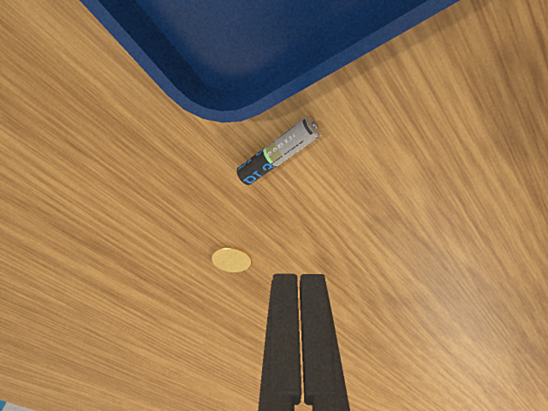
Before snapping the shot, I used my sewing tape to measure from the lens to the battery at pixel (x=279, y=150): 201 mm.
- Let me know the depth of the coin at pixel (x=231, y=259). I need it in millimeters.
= 288
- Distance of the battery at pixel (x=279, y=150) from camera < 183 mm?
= no
